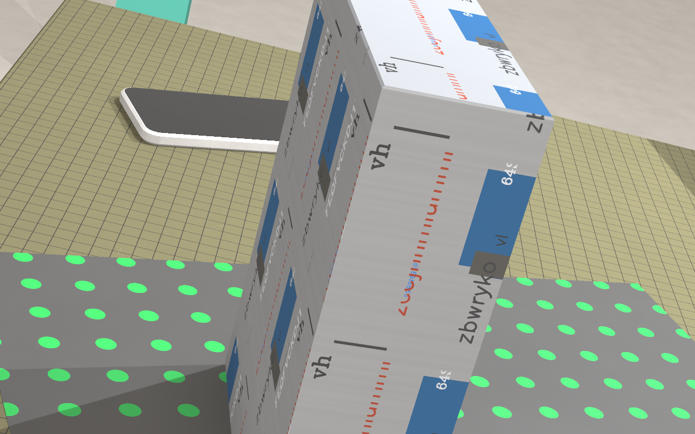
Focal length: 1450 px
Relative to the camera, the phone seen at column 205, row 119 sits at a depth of 886mm.
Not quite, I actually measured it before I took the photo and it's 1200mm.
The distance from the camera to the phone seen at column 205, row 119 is 1200mm.
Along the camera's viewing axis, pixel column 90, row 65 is 1278mm out.
